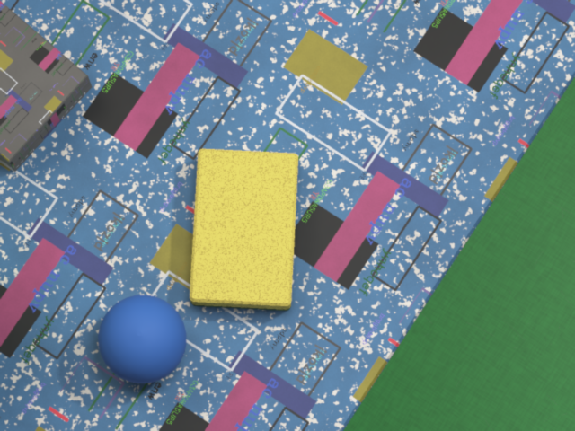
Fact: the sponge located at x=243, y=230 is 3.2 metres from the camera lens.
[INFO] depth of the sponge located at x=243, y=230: 3.2 metres
